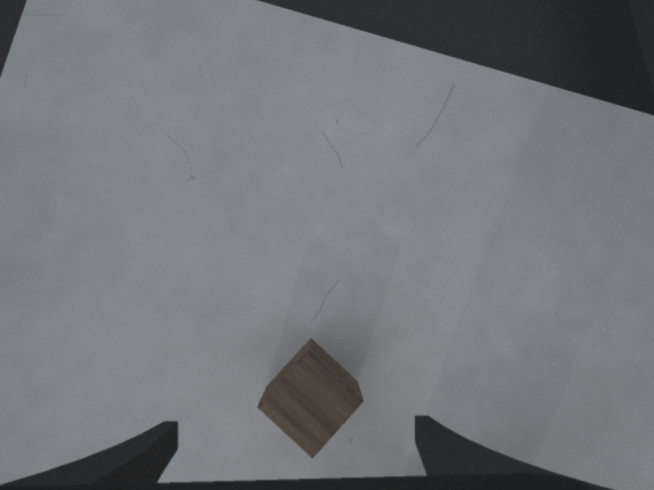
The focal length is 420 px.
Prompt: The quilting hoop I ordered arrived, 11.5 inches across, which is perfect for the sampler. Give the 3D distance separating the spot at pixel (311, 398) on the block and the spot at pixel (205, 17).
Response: 7.4 inches

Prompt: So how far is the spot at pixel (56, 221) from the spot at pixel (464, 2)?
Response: 9.1 inches

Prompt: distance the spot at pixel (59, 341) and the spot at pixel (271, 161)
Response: 5.2 inches

